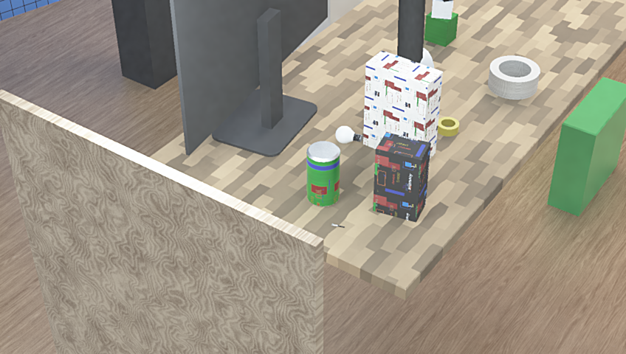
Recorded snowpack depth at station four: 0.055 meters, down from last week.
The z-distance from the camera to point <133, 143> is 3.7 meters.
